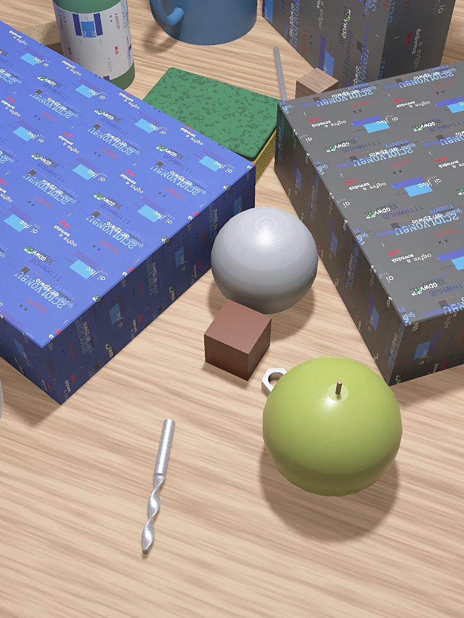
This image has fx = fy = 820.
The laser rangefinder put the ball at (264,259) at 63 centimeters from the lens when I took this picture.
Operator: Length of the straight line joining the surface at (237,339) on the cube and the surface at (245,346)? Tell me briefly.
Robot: I get 0.9 centimeters.
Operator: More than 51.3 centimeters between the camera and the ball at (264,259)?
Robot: Yes
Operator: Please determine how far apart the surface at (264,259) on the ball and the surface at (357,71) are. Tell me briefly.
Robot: It comes to 29.4 centimeters.
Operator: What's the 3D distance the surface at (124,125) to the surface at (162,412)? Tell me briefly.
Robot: I get 25.8 centimeters.
